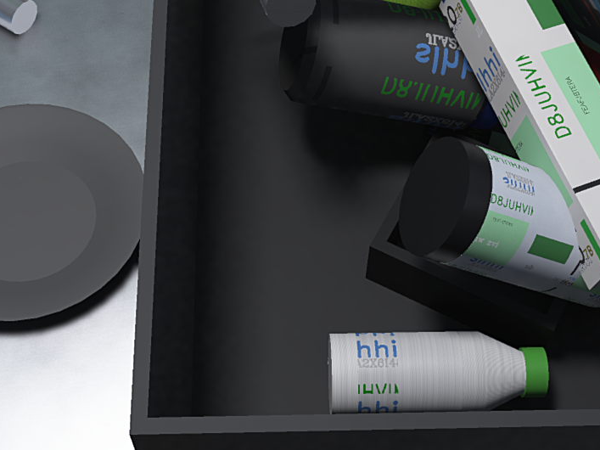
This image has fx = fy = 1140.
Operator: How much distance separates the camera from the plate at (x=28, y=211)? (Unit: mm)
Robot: roughly 762 mm
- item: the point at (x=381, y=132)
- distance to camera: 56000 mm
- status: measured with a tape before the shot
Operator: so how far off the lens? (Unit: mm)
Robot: It looks closer to 800 mm, so I'd double-check that 56000 mm.
